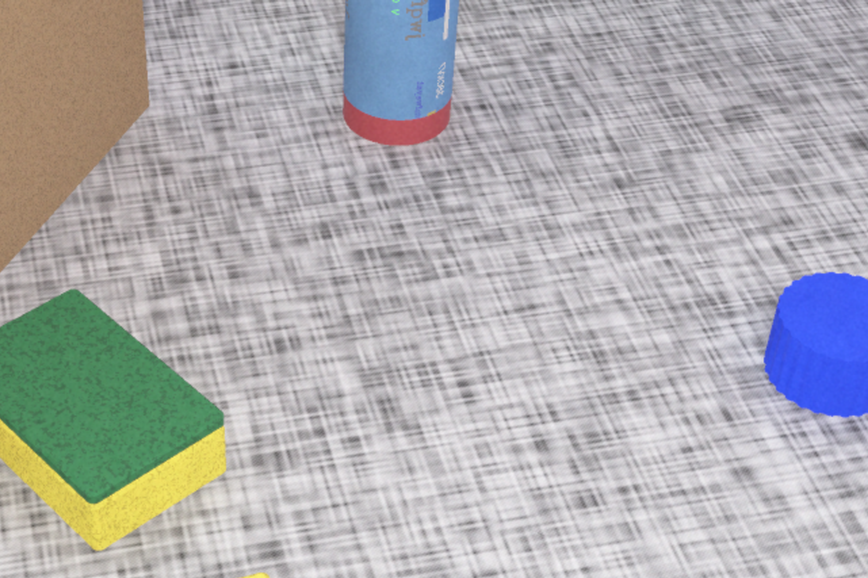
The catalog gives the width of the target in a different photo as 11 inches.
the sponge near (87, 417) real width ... 2.7 inches
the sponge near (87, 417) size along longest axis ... 4 inches
